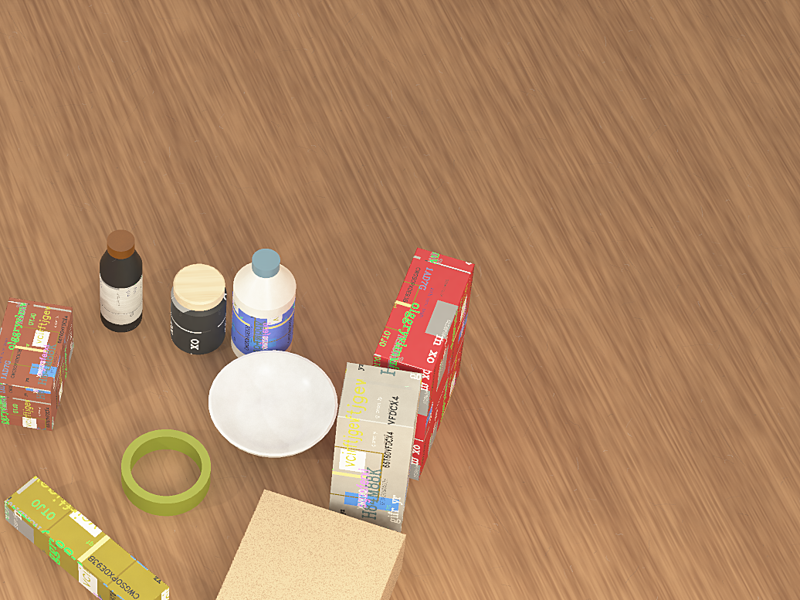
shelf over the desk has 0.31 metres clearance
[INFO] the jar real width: 0.06 metres.
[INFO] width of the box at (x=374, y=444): 0.08 metres.
